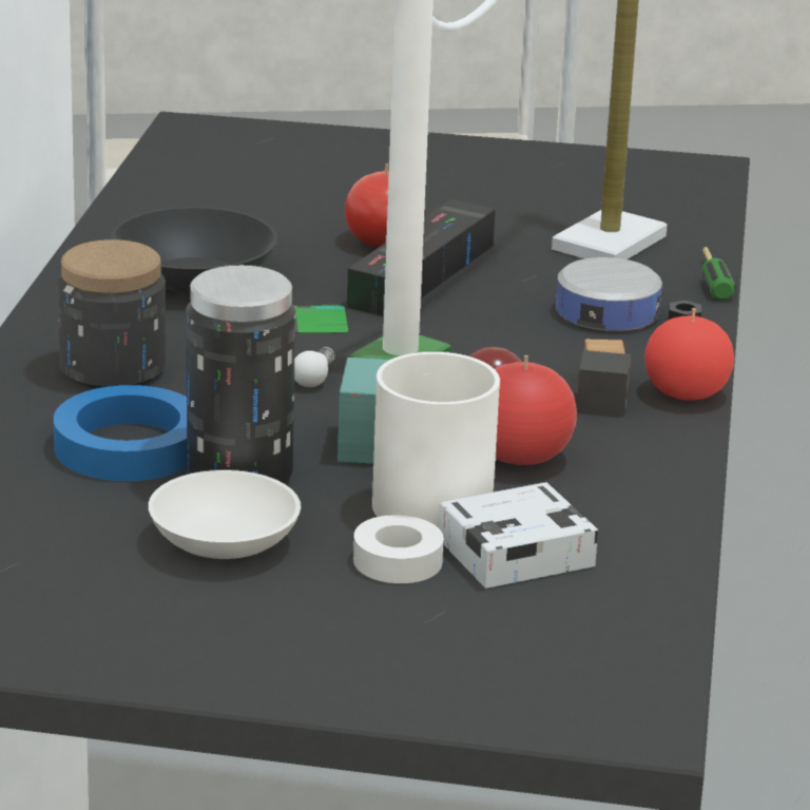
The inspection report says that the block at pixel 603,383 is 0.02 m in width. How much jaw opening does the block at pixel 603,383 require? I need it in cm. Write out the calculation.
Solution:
Actual size = 2.0 cm (from the question)
No estimate is needed, so the answer is 2.0 cm.
